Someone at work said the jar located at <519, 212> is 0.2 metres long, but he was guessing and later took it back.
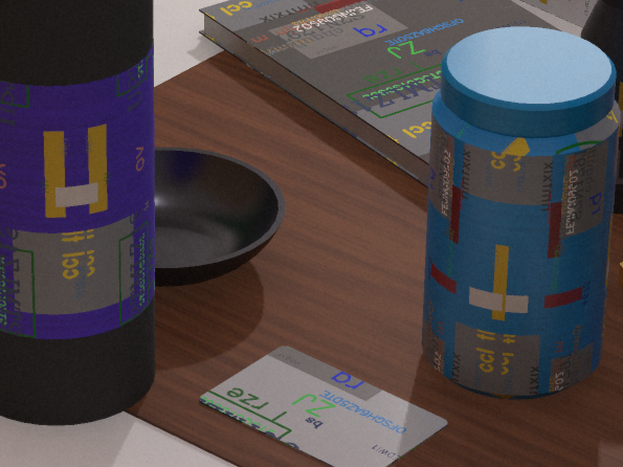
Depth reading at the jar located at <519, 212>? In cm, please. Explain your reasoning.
Real size ≈ 14.8 cm
Edge pixels: (504, 398), (532, 27)
Apparent size = √((532 − 504)² + (398 − 27)²) = 372 px
Focal length ≈ 3300 px
Depth = focal length × real size / apparent size = 3300 × 14.8 / 372 = 131.3 cm
